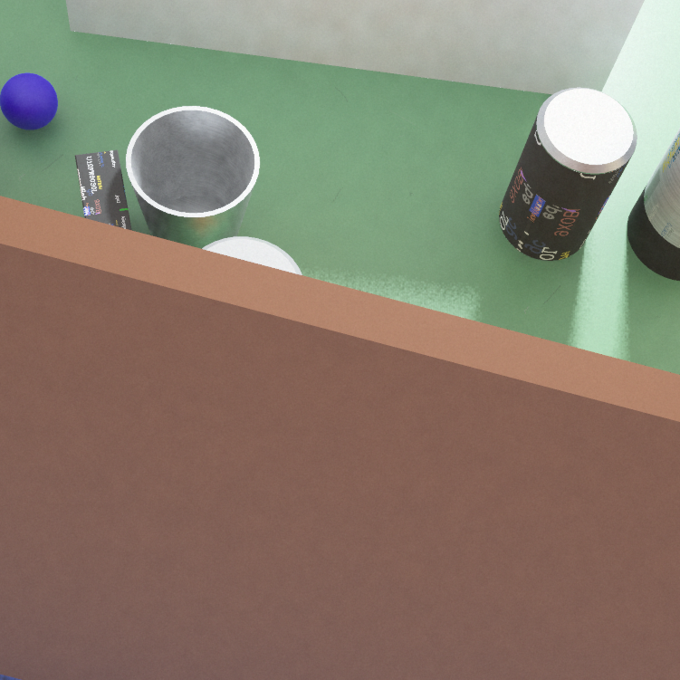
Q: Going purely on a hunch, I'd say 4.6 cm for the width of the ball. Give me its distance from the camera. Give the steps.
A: Real size ≈ 3.8 cm
Endpoints: (0, 101), (57, 101)
Apparent size = 57 - 0 = 57 px
Focal length ≈ 1230 px
Distance = focal length × real size / apparent size = 1230 × 3.8 / 57 = 82.0 cm
